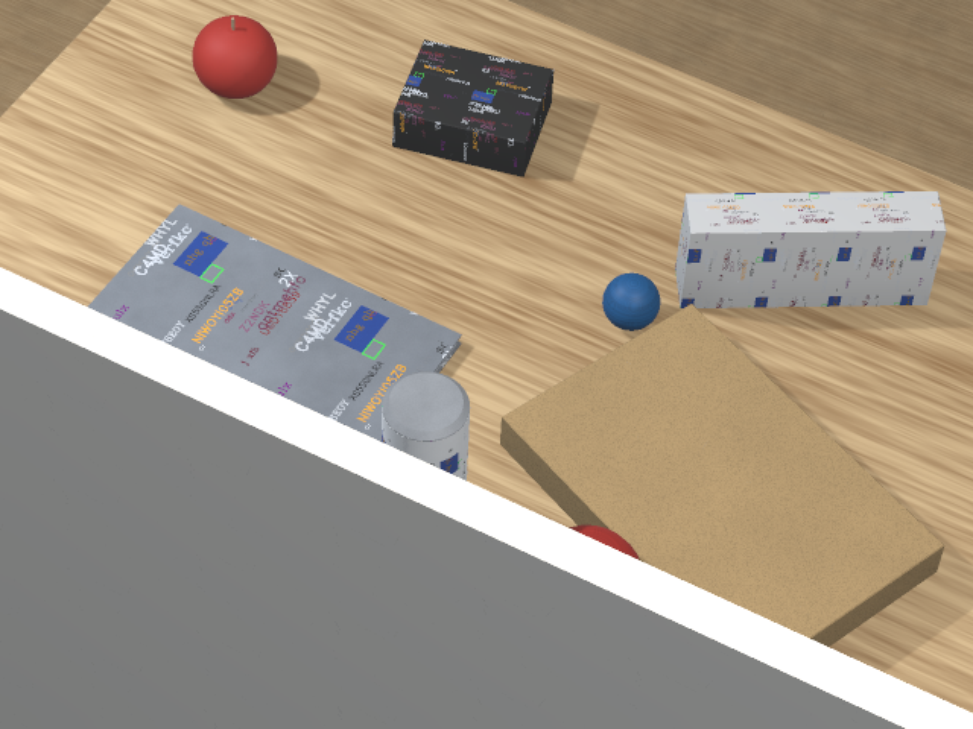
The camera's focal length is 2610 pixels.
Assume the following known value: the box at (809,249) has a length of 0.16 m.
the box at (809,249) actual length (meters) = 0.16
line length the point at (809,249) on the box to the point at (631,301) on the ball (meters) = 0.11
